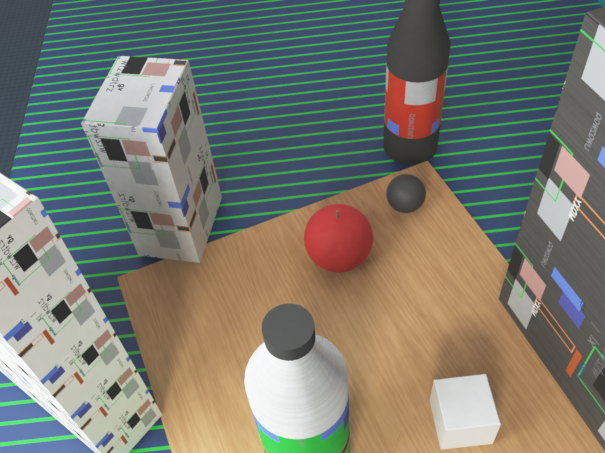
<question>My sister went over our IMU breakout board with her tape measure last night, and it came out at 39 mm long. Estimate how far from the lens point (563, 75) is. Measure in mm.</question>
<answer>812</answer>
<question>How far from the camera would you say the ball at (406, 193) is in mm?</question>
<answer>664</answer>
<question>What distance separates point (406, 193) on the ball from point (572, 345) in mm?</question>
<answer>216</answer>
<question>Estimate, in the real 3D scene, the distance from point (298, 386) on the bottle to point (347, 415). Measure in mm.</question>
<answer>75</answer>
